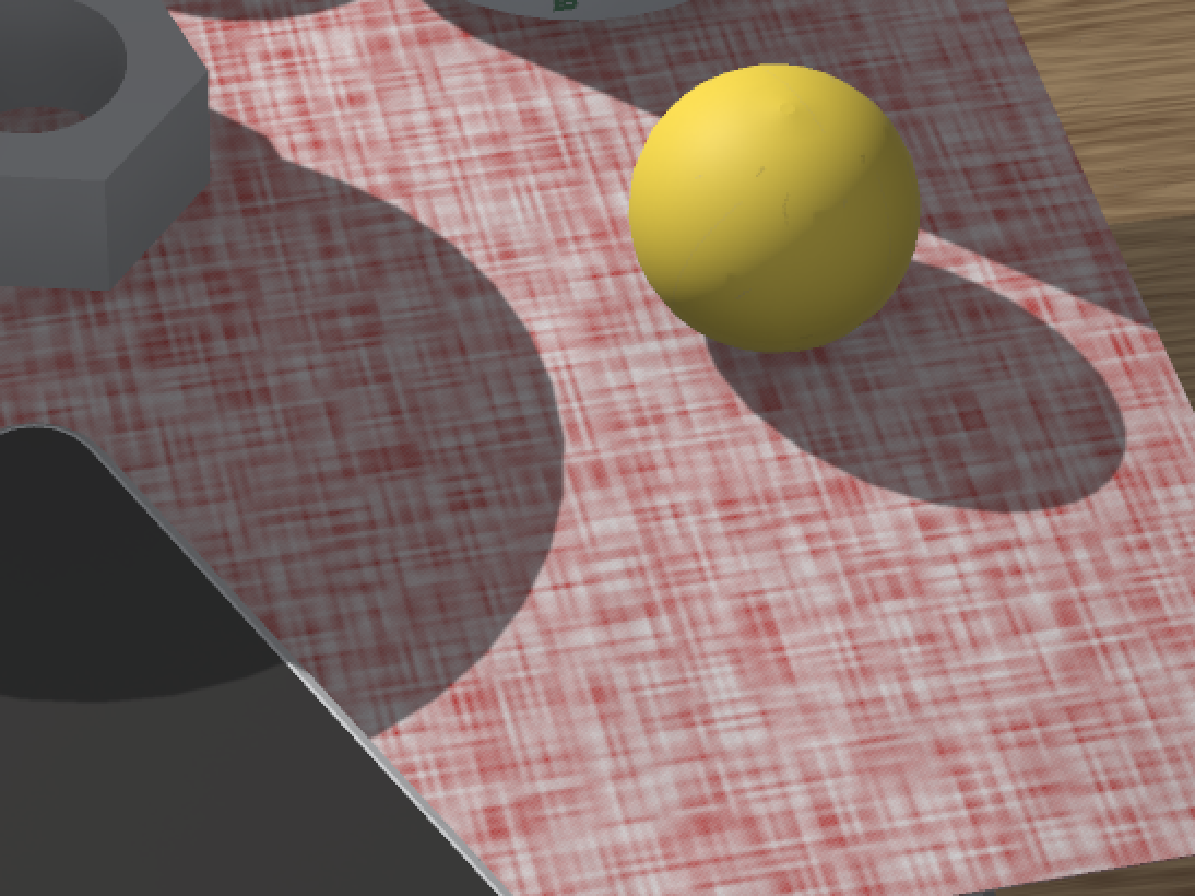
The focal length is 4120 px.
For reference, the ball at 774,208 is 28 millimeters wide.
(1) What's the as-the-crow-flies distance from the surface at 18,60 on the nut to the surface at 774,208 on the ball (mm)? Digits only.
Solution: 87
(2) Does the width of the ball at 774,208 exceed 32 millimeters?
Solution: No.
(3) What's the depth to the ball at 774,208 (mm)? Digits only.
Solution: 400
